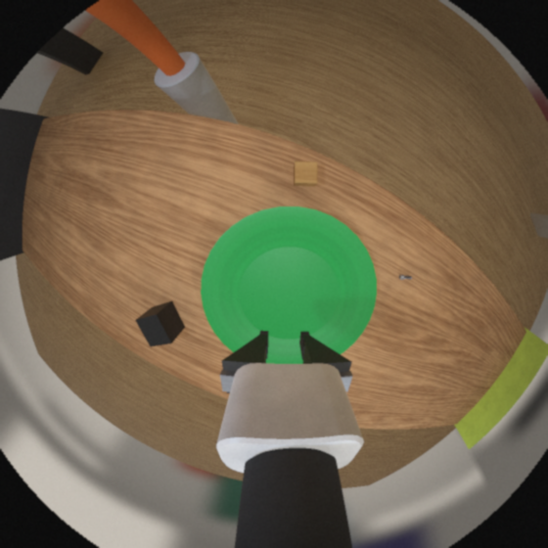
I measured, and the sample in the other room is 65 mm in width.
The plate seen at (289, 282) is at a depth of 298 mm.
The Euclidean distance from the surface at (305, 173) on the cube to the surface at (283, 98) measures 1180 mm.
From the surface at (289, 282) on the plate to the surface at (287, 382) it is 209 mm.
